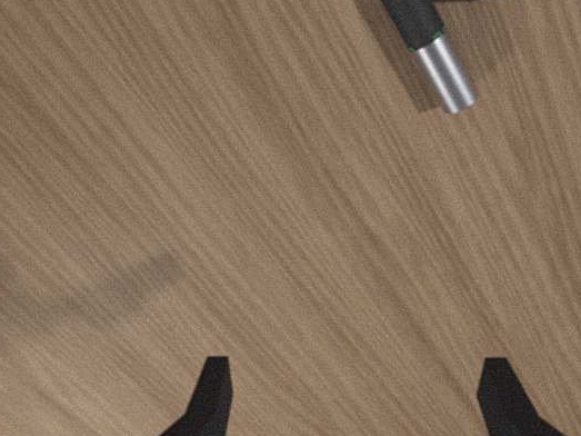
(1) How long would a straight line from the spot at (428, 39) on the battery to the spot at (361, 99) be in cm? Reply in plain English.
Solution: Somewhere around 4.5cm.
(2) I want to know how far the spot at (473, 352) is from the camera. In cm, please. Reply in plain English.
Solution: It's roughly 32.8cm from the lens.
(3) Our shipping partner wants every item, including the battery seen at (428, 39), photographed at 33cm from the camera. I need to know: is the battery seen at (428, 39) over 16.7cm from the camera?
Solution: yes
